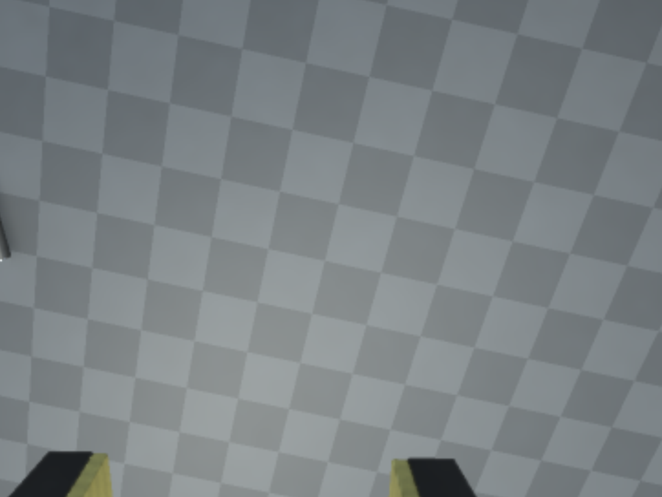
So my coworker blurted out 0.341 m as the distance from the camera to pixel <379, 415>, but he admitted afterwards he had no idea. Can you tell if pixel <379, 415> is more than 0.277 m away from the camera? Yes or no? yes
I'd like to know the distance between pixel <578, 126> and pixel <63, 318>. approximately 0.31 m
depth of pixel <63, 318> approximately 0.317 m
